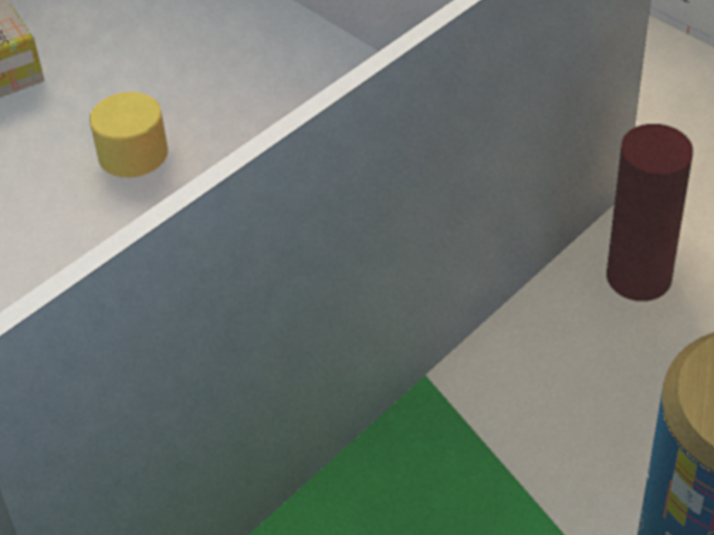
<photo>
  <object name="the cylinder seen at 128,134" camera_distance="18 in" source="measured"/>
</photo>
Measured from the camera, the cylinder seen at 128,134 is 18 in away.
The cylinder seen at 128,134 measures 0.9 in across.
